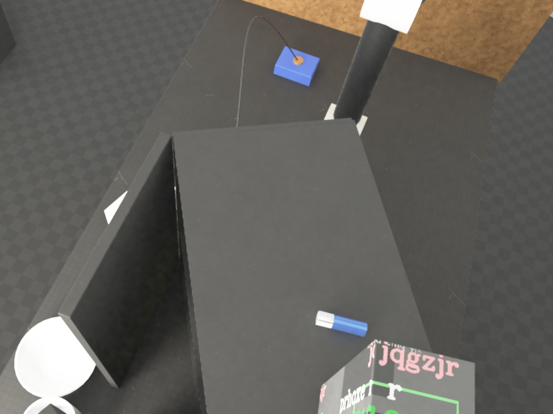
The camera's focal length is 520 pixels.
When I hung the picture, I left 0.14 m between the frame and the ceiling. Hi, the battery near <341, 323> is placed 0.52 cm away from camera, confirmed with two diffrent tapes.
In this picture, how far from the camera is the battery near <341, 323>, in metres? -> Roughly 0.524 m. The 0.52 cm figure must have the wrong number or unit.
